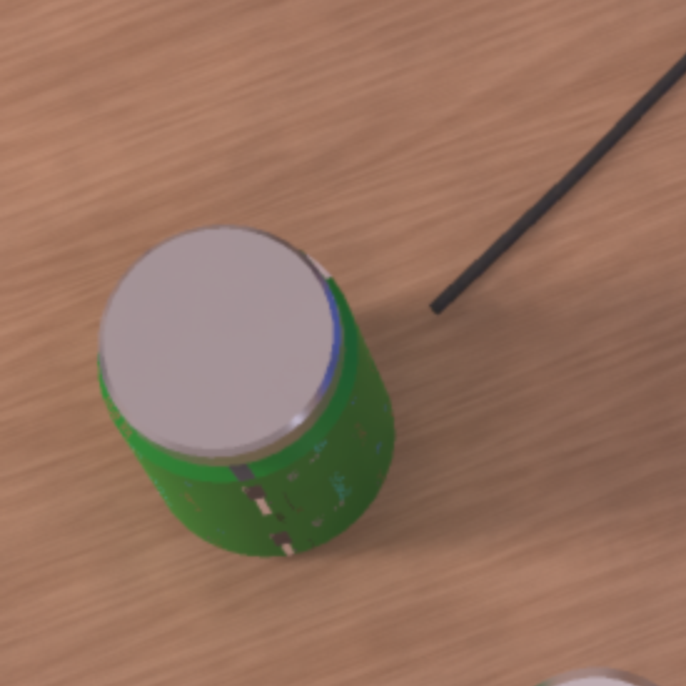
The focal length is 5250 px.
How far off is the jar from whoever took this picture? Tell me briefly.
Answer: Estimated at 160 cm.
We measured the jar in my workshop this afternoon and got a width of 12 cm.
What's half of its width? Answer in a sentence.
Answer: That would be 6 cm.
